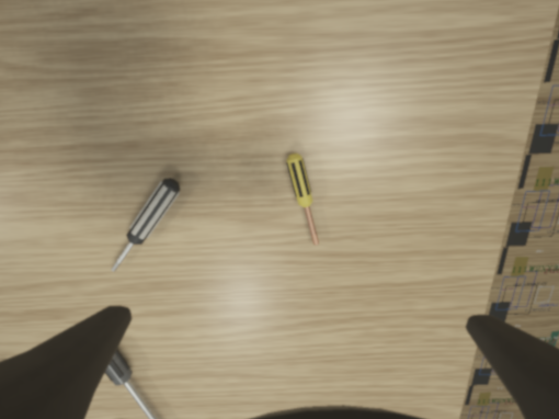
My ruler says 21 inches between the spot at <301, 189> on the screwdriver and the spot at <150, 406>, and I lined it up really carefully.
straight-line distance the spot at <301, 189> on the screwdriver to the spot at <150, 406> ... 21 inches
